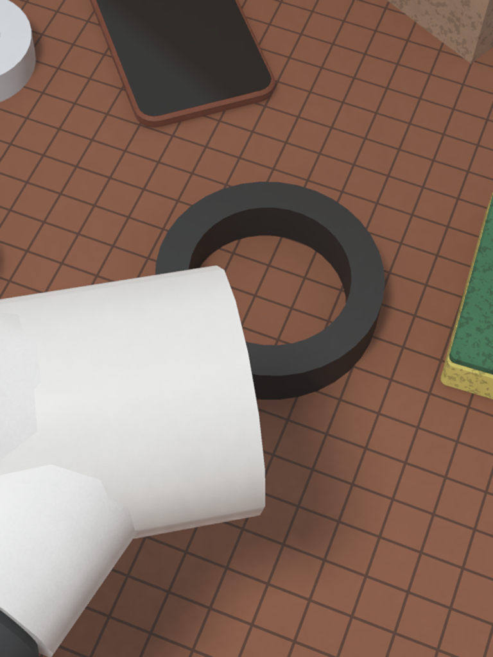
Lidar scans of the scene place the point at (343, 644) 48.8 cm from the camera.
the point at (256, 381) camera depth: 52.8 cm.
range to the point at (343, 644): 48.8 cm.
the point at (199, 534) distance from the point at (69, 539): 17.8 cm.
